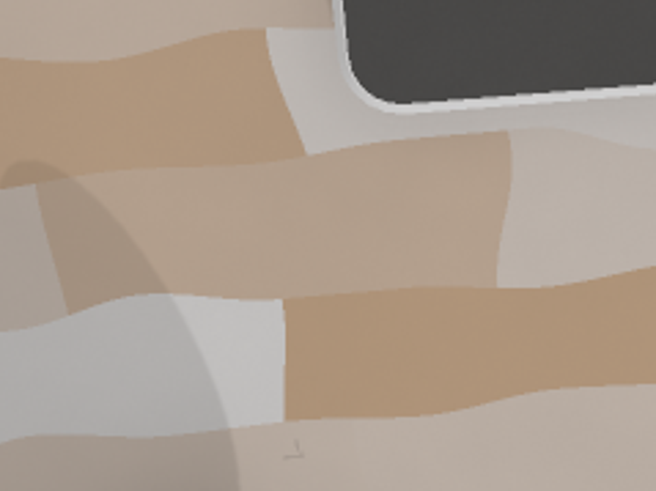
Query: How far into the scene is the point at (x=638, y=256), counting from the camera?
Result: 21.7cm
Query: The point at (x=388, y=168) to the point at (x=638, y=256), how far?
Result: 5cm
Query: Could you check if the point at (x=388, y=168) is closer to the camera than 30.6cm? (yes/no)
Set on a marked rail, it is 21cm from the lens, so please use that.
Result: yes
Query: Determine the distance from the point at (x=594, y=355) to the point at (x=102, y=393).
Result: 9.2cm
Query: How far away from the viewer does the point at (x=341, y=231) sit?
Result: 21.4cm
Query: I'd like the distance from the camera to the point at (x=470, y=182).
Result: 20.9cm
